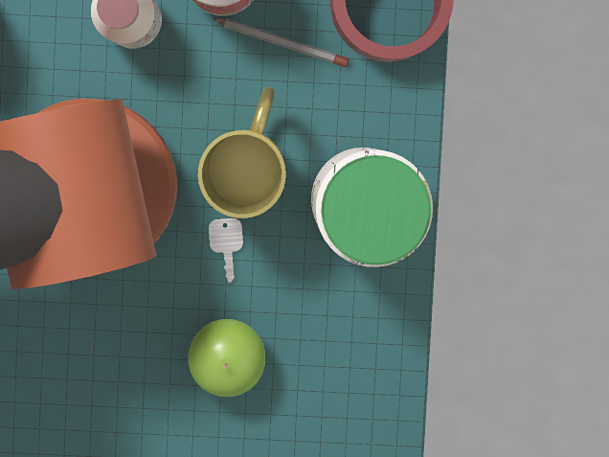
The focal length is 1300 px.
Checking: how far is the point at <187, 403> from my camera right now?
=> 108.7 centimeters.
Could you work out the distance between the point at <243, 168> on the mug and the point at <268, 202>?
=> 9.2 centimeters.
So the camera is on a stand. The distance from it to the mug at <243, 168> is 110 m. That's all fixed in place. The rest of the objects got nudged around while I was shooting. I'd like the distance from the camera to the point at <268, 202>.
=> 98.4 centimeters.
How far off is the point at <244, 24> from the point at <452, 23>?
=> 78.3 centimeters.
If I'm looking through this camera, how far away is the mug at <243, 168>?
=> 110 m can't be right. It looks like about 106.8 centimeters.
